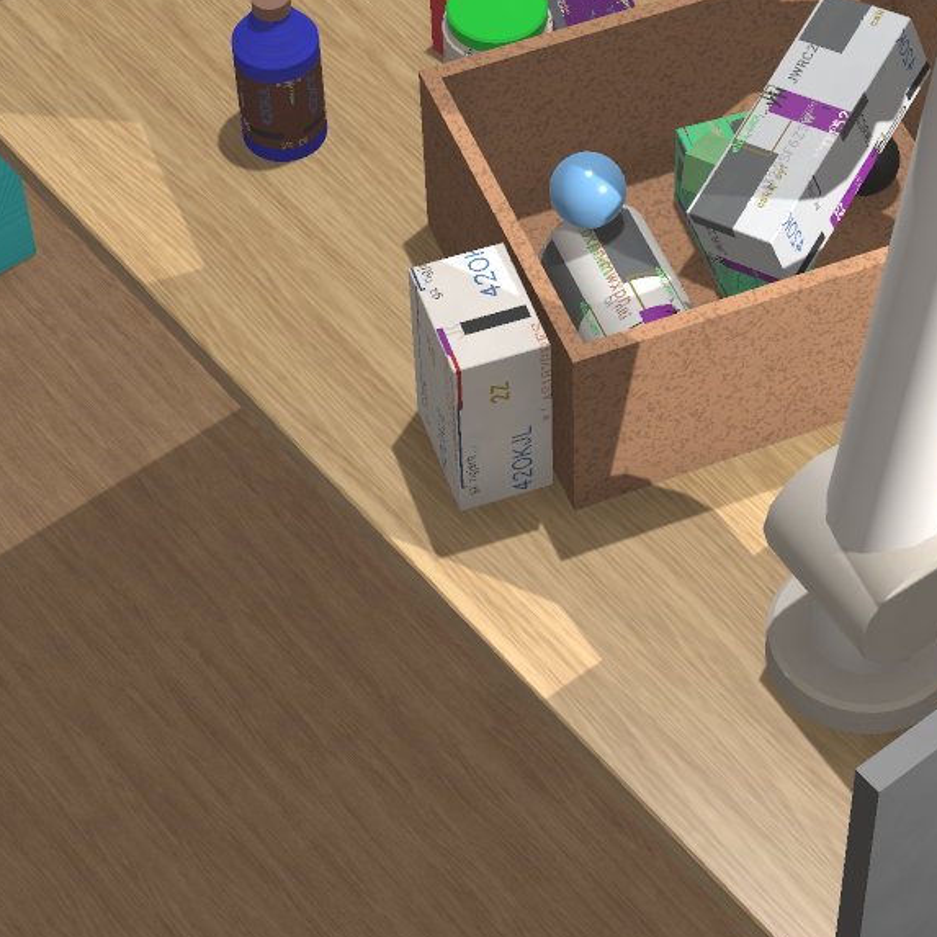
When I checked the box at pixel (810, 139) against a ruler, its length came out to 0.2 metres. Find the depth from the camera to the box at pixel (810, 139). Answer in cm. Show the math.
True size ≈ 20.0 cm (from the question)
Opposite edges: (731, 267), (888, 12)
Apparent size = √((888 - 731)² + (267 - 12)²) = 299 px
Focal length ≈ 3210 px
Distance = focal length × true size / apparent size = 3210 × 20.0 / 299 = 214.7 cm
